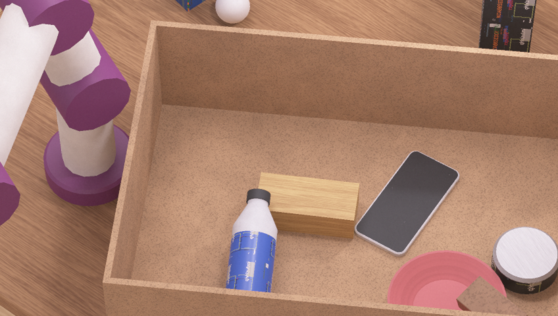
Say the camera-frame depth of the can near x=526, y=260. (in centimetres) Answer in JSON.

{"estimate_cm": 293}

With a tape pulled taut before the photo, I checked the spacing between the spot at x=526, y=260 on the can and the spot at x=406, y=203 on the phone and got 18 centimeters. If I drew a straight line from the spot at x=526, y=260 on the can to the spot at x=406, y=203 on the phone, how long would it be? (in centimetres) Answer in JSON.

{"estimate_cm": 18}

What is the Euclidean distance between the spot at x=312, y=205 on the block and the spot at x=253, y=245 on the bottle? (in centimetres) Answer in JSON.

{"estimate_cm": 12}

